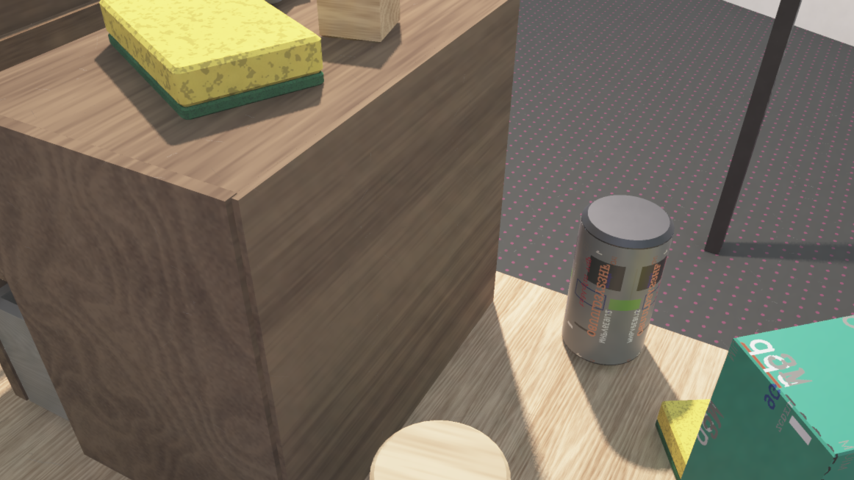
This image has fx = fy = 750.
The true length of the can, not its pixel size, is 132 mm.
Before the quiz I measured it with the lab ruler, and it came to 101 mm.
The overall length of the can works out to 101 mm.
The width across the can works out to 48 mm.
